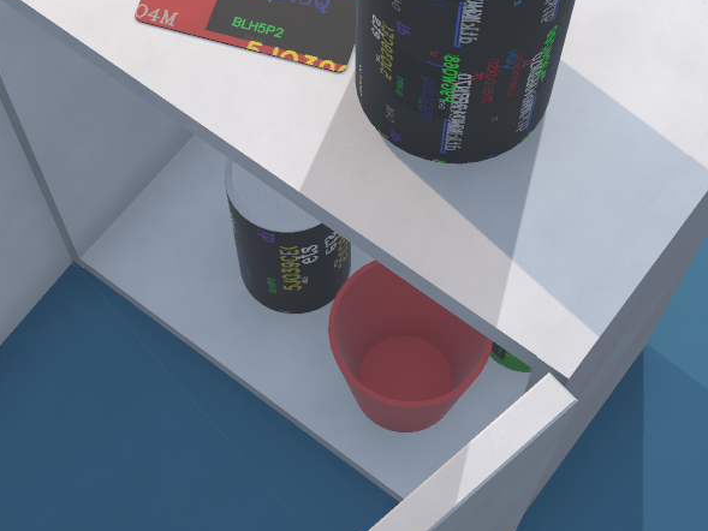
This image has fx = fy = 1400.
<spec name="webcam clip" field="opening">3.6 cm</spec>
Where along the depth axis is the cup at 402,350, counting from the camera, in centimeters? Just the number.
80.8
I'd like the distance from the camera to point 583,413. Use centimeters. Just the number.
69.6
